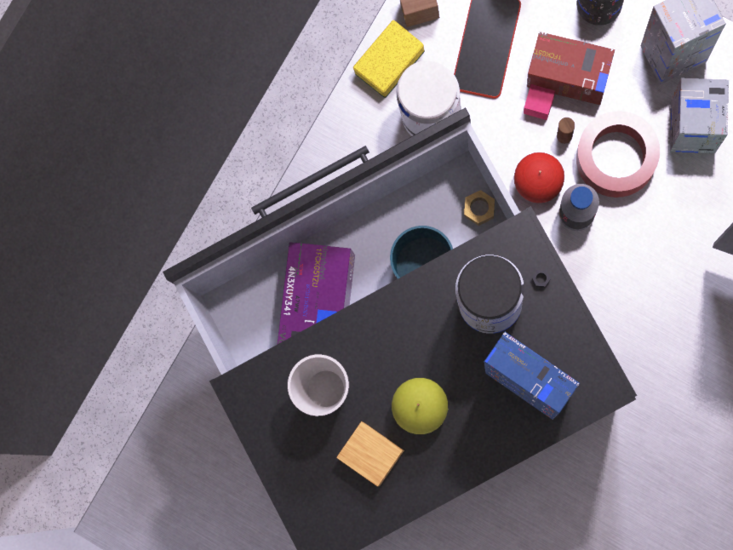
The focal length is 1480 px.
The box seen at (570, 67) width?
0.11 m
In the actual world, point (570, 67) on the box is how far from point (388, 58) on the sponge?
0.26 m
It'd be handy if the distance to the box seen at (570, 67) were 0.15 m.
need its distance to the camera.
2.07 m
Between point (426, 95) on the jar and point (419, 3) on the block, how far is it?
0.18 m
